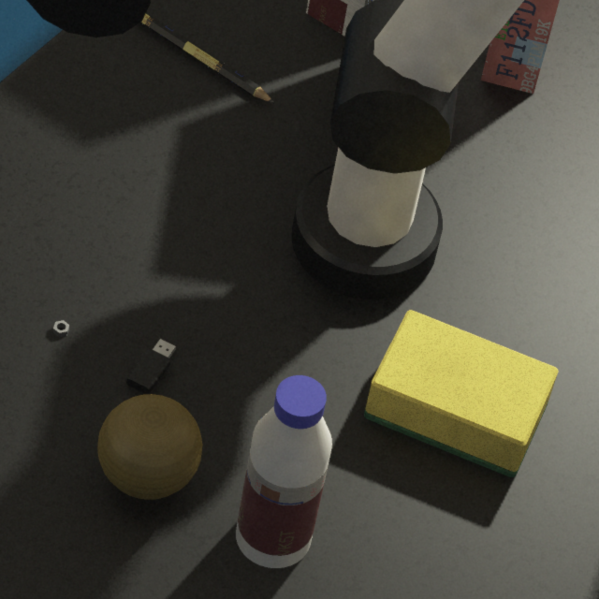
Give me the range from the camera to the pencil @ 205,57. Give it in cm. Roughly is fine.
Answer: Roughly 188 centimeters.
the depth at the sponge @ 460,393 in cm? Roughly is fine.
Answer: Roughly 168 centimeters from the viewpoint.
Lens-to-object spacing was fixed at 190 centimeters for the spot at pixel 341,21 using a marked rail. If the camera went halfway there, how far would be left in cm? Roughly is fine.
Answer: That would be 95 centimeters.
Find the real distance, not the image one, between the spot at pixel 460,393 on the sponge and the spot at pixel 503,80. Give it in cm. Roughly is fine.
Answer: 32 centimeters
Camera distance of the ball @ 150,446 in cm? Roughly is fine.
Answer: The depth is 159 centimeters.
